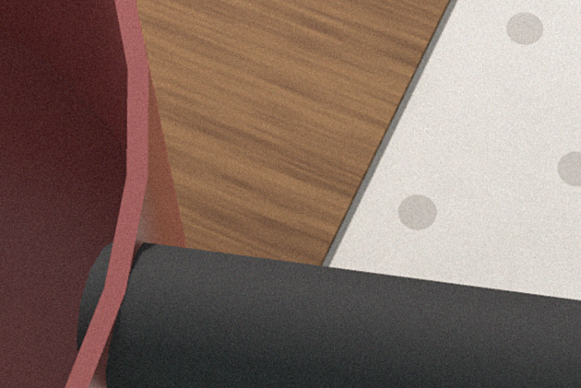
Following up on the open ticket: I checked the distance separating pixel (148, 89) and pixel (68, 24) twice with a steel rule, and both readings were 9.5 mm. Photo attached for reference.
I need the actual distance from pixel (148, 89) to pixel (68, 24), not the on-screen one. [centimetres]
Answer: That 9.5 mm doesn't fit this picture. I'd estimate 9.5 centimetres.
